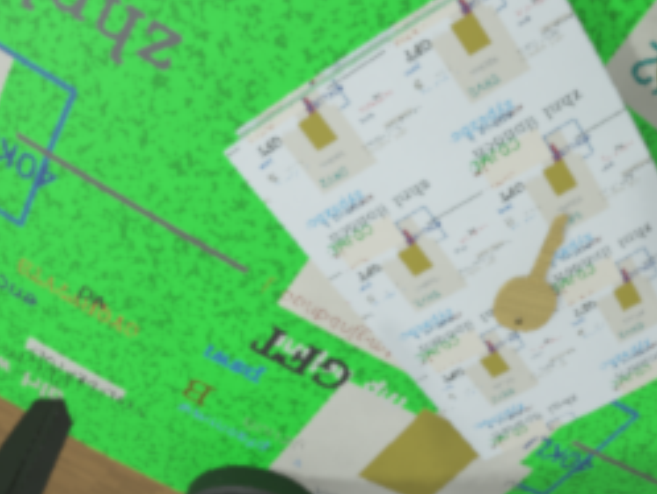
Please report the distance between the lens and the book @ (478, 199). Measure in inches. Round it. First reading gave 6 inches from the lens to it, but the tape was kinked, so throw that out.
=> 11
